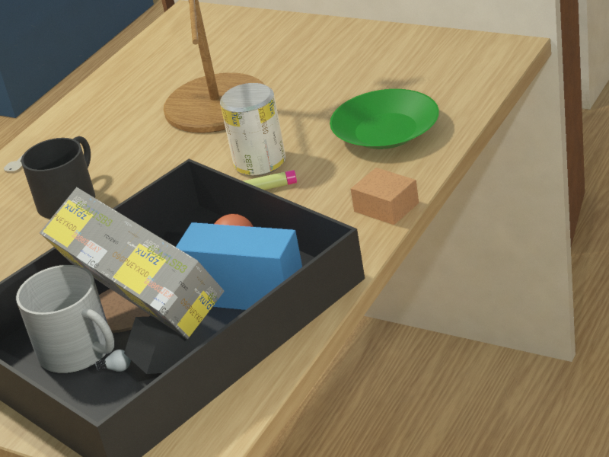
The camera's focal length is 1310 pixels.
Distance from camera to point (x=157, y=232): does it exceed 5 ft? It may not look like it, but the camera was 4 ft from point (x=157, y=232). No.
